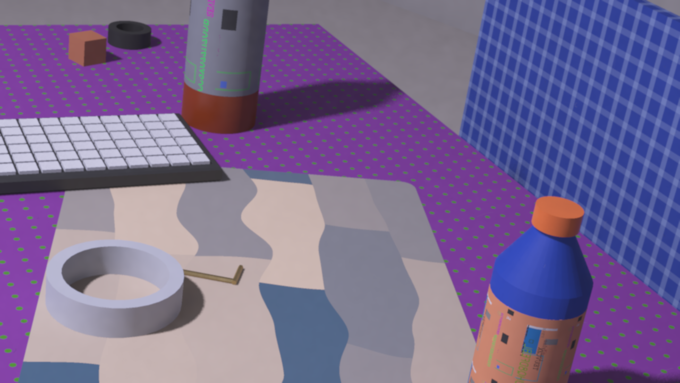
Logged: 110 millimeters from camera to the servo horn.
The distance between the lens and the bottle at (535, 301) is 688 millimeters.
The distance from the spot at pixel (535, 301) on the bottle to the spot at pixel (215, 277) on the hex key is 274 millimeters.
